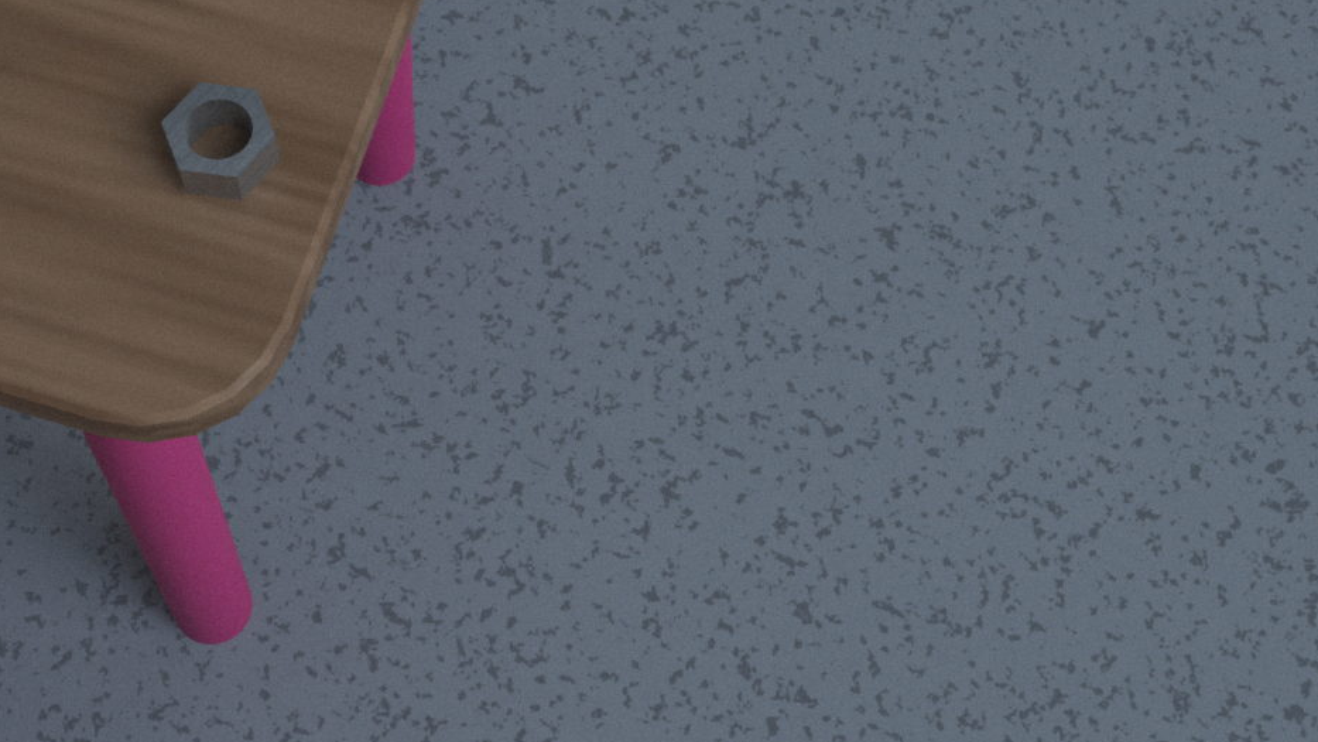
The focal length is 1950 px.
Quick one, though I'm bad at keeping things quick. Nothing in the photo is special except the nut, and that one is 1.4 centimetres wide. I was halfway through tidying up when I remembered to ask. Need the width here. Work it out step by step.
Physical span = 1.4 cm, as given
There's nothing to calculate: the width is 1.4 cm.
